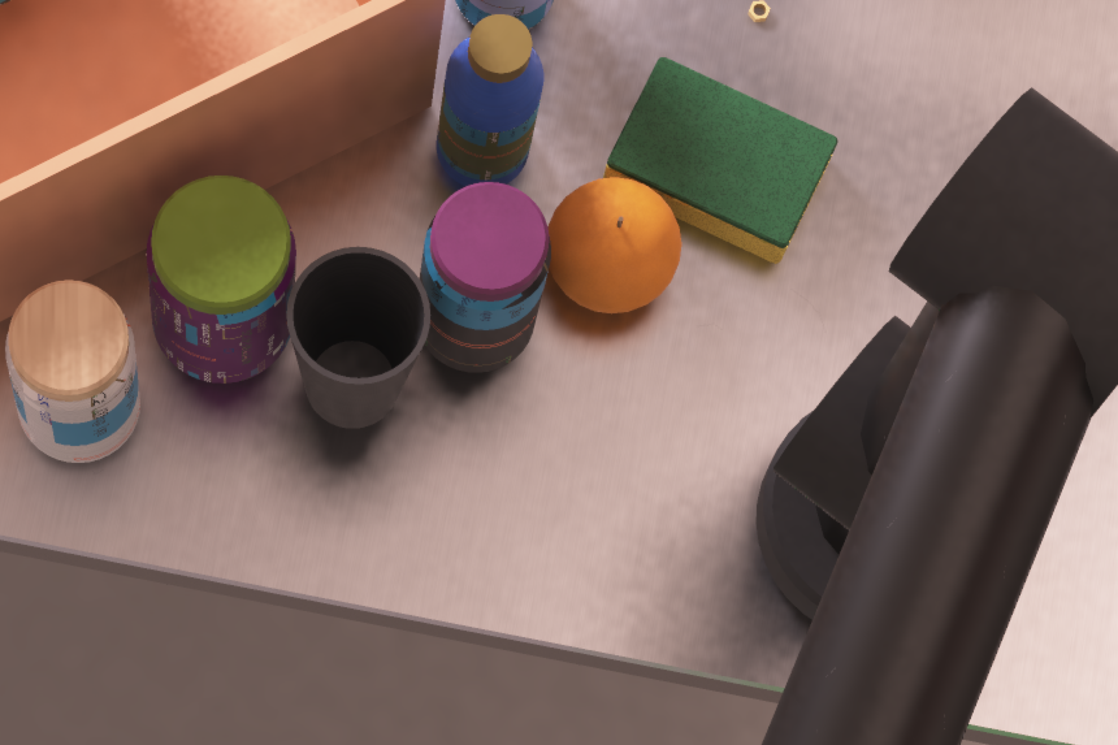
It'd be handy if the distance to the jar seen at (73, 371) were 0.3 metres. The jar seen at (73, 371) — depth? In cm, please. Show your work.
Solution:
True size ≈ 6.0 cm
Edges: (11, 382), (135, 361)
Size in the image = √((135 − 11)² + (382 − 361)²) = 126 px
Focal length ≈ 3770 px
Depth = focal length × true size ÷ size in the image = 3770 × 6.0 ÷ 126 = 179.5 cm
